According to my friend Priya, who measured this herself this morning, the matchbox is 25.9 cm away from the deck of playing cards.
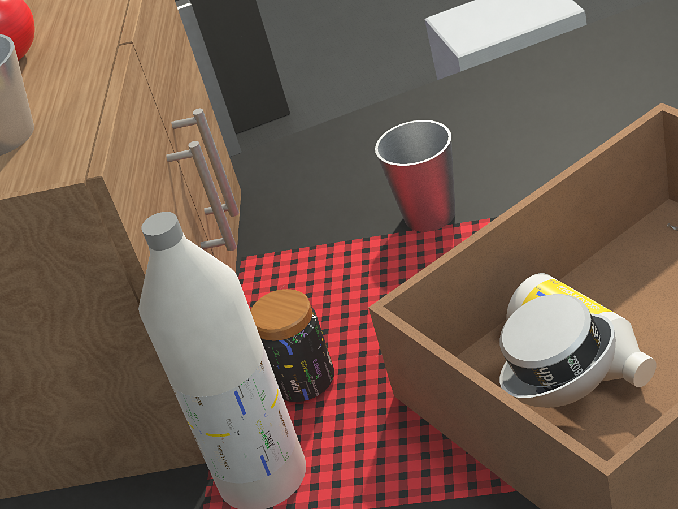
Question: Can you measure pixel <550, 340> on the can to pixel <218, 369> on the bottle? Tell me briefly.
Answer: Straight line: 28.9 cm.

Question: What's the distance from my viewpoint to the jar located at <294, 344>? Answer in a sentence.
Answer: I'd say 118.4 cm.

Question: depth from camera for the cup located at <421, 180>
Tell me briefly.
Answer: Estimated at 134.5 cm.

